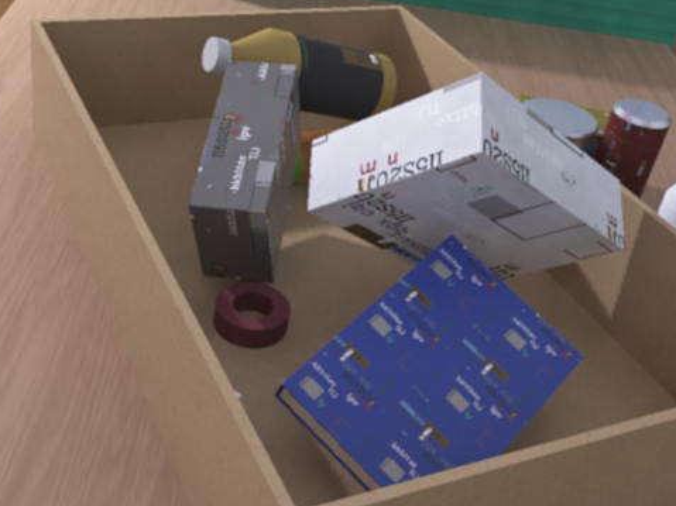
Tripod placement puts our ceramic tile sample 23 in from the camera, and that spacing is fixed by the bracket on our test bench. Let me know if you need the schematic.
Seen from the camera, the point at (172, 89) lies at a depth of 38.3 in.
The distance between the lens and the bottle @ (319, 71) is 33.5 in.
